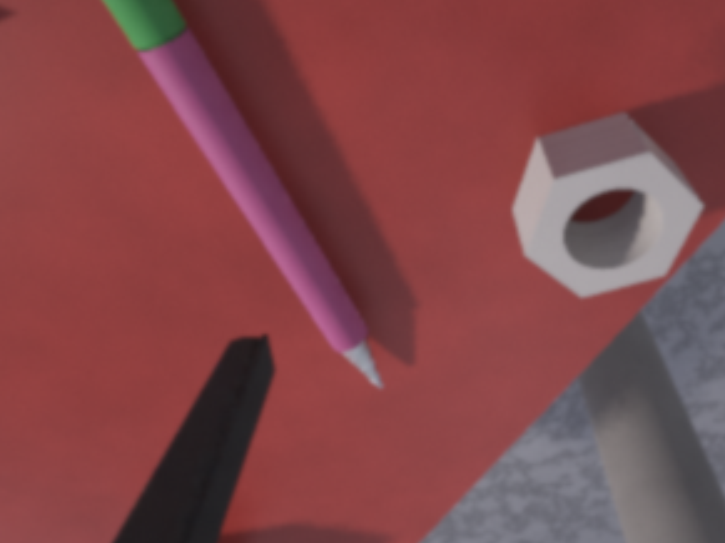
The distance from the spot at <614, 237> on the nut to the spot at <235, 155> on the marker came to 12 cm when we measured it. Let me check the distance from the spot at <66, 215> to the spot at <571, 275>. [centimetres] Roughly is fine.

approx. 16 cm

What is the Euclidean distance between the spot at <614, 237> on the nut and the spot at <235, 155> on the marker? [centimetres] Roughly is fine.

12 cm

